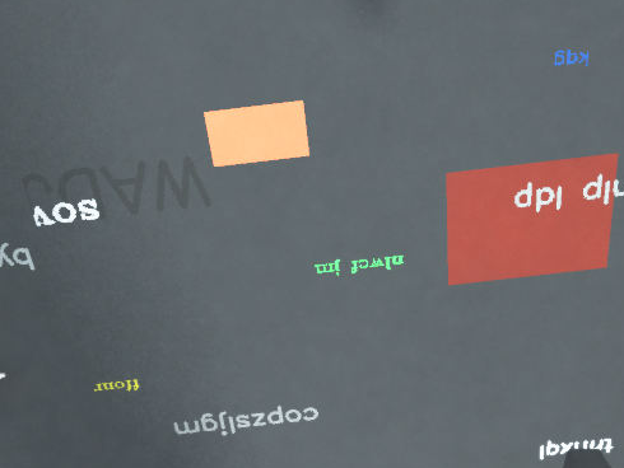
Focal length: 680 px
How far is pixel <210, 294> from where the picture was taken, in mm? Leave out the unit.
239
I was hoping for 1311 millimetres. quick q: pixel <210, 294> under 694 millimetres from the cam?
Yes
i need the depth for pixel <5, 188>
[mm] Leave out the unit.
215
